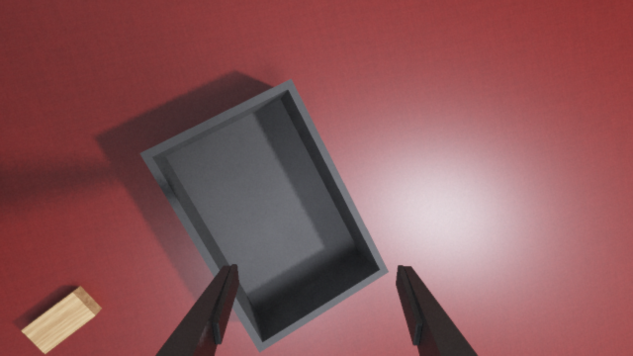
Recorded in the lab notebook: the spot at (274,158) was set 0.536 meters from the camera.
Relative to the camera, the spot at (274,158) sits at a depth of 0.536 meters.
